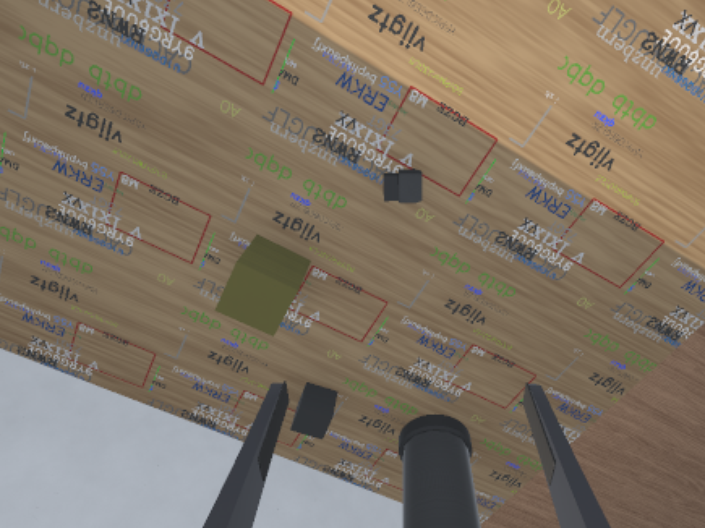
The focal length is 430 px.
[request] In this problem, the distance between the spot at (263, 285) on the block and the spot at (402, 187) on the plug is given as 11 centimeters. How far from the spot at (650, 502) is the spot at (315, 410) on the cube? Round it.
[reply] Straight line: 152 centimeters.
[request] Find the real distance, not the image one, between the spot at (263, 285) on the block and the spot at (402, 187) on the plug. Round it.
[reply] 11 centimeters
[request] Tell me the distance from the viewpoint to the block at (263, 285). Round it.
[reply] It's 28 centimeters away.
